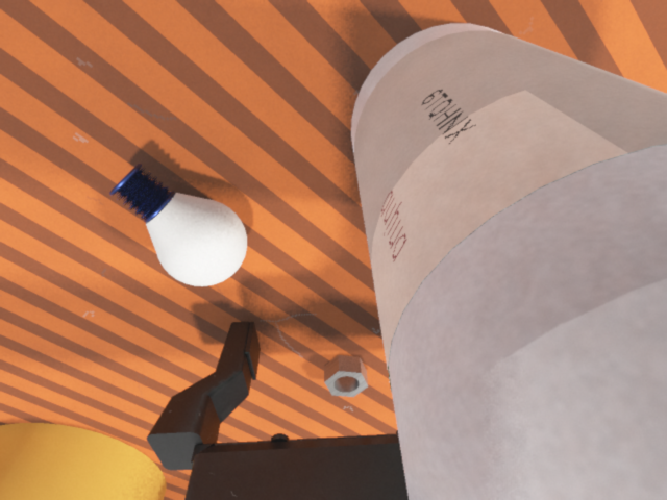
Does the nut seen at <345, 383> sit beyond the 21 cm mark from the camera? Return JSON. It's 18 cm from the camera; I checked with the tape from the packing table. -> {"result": false}
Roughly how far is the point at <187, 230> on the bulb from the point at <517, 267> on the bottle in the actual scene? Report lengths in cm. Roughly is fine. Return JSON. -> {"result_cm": 10}
